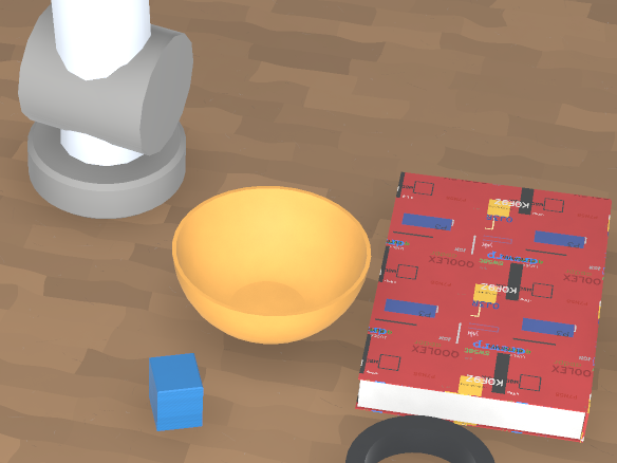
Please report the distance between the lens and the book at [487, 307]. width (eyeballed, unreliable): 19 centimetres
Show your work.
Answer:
Physical size ~ 15.9 cm
Endpoints: (377, 289), (598, 321)
Apparent size = sqrt((598 - 377)**2 + (321 - 289)**2) = 223 px
Focal length ~ 2300 px
Depth = focal length * physical size / apparent size = 2300 * 15.9 / 223 = 164.0 cm
